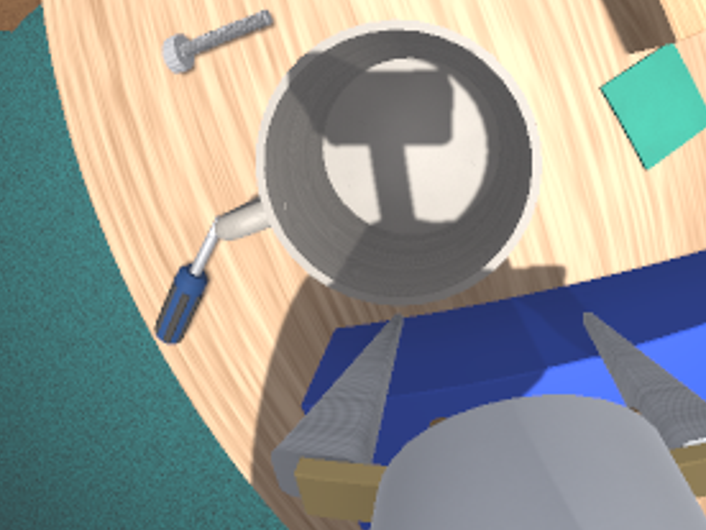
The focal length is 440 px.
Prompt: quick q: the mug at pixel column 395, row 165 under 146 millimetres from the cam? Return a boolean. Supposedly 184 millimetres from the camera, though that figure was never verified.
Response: False.

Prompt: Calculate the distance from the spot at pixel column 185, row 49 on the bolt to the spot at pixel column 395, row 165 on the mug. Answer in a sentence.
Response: As the crow flies, the spot at pixel column 185, row 49 on the bolt to the spot at pixel column 395, row 165 on the mug is 118 millimetres.

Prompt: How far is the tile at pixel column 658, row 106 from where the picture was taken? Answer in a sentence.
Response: The tile at pixel column 658, row 106 has a depth from the camera of 162 millimetres.

